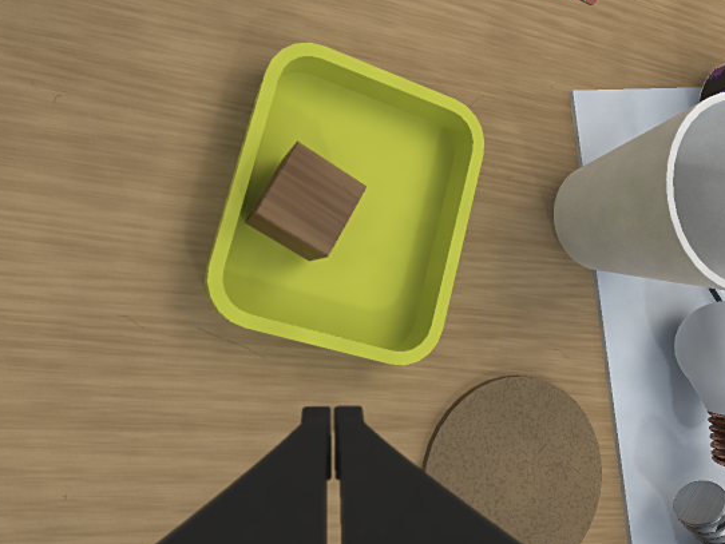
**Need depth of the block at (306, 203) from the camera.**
20.8 cm

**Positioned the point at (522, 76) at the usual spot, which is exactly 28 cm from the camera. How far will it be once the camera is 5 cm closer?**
23 cm

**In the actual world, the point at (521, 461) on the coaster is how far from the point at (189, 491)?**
15.2 cm

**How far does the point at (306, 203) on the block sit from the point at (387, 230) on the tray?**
5.5 cm

